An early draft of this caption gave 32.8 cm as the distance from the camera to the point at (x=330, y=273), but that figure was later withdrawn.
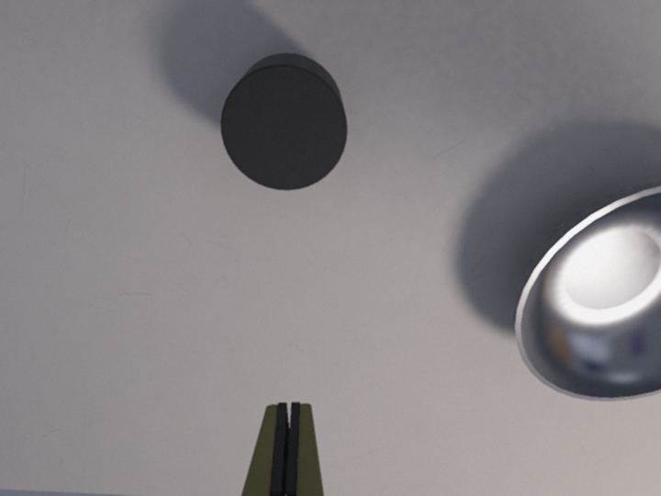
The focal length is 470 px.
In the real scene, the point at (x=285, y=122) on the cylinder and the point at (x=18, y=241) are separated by 17.8 cm, point to point.
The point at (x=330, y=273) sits 28.2 cm from the camera.
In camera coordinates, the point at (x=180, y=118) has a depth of 23.5 cm.
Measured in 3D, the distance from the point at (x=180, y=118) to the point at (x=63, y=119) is 5.8 cm.
